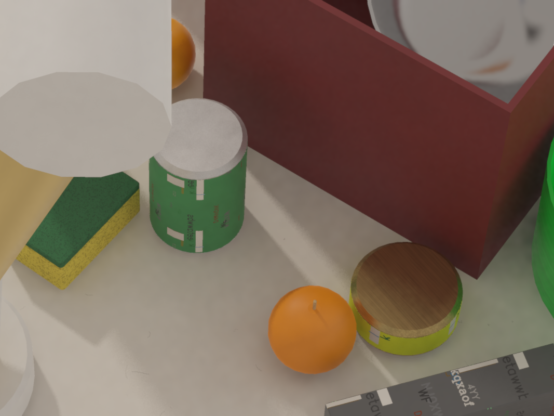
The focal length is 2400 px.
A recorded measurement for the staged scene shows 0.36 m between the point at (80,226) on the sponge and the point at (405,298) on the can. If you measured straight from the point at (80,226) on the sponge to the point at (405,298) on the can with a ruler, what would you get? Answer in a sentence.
Taking depth into account, the point at (80,226) on the sponge and the point at (405,298) on the can are 0.36 m apart.
